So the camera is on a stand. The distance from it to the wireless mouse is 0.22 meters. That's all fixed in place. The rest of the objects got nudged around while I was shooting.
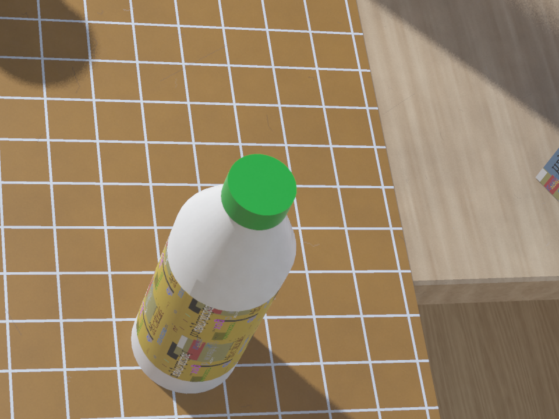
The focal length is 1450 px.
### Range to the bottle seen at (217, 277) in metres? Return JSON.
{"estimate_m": 0.63}

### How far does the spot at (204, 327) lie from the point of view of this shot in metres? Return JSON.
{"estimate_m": 0.664}

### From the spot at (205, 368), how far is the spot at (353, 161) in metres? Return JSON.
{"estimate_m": 0.18}

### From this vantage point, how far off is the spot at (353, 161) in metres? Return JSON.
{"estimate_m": 0.826}

